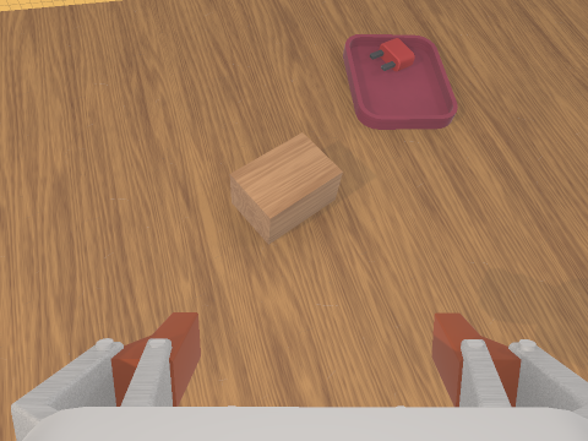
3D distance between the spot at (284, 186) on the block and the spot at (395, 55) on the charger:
24.7 cm
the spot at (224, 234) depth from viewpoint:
43.5 cm
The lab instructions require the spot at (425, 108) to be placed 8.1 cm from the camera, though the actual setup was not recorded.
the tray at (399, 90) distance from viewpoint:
54.7 cm
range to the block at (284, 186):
41.2 cm
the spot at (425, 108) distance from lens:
53.5 cm
